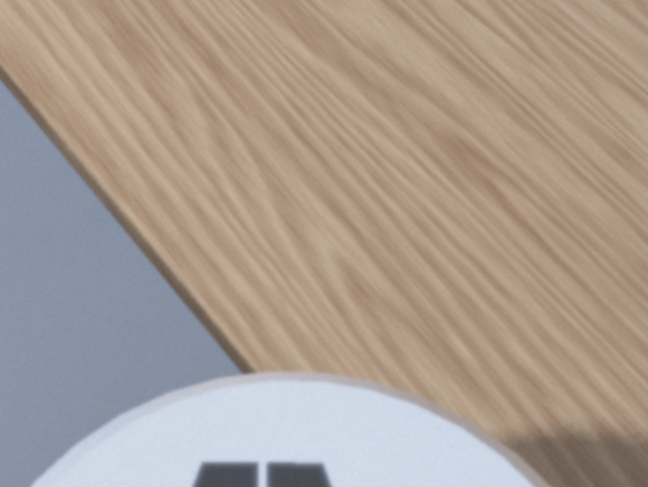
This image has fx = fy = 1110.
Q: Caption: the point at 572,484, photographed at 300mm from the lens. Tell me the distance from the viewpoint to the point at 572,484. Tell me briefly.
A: That's 300mm.
